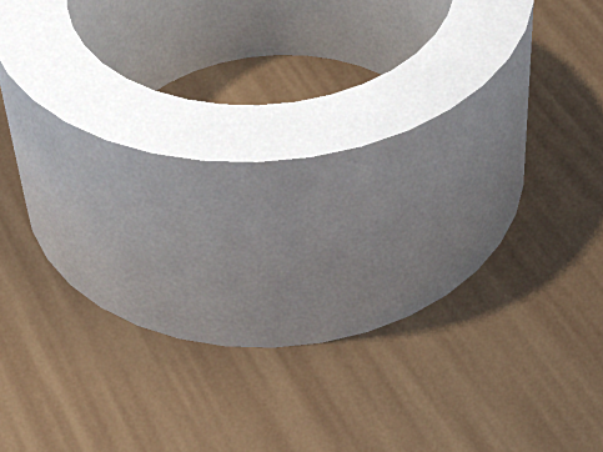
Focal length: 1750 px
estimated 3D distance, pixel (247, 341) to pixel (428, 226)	4.2 centimeters
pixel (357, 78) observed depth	39.8 centimeters
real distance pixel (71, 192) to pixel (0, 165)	5.6 centimeters
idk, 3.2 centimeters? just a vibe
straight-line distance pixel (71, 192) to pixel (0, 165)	5.6 centimeters
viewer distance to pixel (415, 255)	33.3 centimeters
